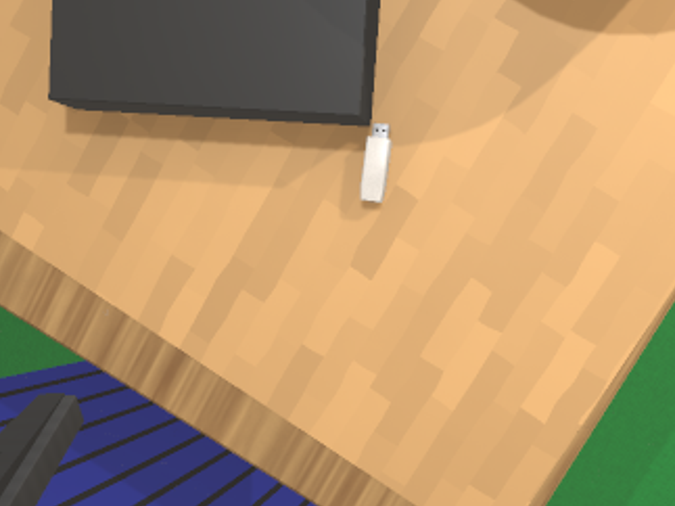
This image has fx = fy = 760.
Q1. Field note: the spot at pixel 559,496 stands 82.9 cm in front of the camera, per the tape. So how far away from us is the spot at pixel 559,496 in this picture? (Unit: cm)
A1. 82.9 cm

